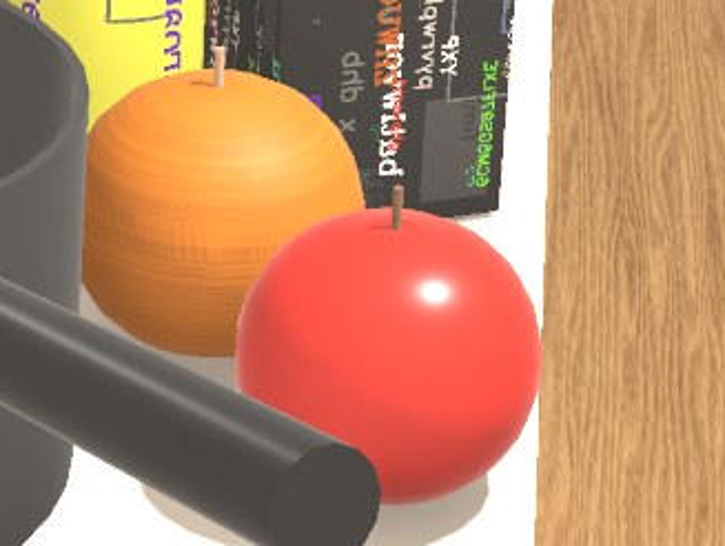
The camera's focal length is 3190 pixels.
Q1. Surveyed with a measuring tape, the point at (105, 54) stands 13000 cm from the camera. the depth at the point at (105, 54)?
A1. I think there's been a mix-up: it looks like 83.3 cm, not 13000 cm.

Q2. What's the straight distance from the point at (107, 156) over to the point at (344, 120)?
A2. 10 cm

